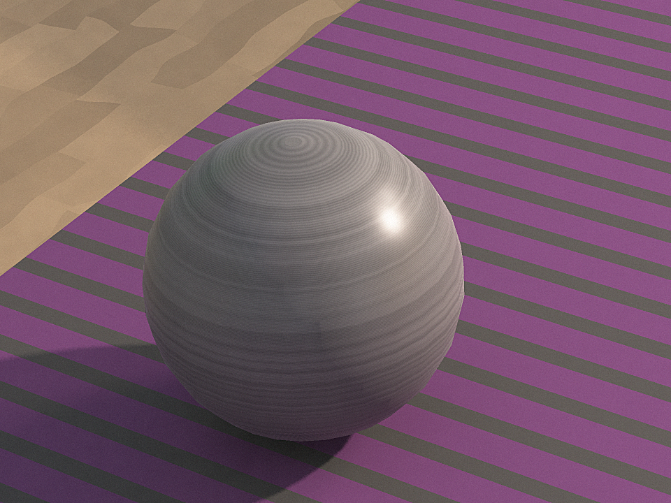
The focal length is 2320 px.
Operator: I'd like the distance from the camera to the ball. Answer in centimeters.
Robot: Estimated at 44.9 cm.
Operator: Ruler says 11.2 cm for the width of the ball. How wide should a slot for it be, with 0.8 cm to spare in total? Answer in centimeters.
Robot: Going by the figure you gave, it's 12 cm.
